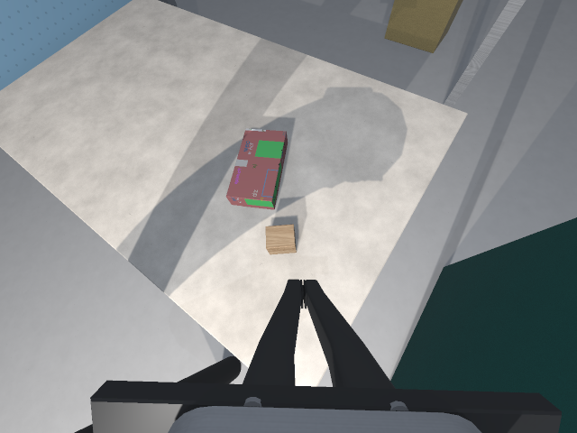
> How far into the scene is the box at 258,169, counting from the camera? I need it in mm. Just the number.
454
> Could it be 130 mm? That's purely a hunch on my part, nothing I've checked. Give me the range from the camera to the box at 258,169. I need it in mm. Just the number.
454
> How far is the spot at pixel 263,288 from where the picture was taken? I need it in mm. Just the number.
403
